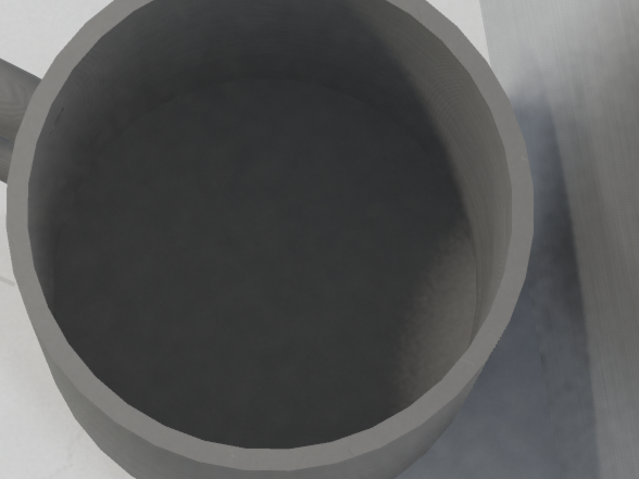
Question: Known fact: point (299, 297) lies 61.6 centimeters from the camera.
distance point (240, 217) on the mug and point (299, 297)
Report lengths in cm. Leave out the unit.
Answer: 1.6

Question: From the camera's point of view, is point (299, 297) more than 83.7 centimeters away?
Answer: Nope

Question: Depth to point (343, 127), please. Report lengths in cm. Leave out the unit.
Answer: 62

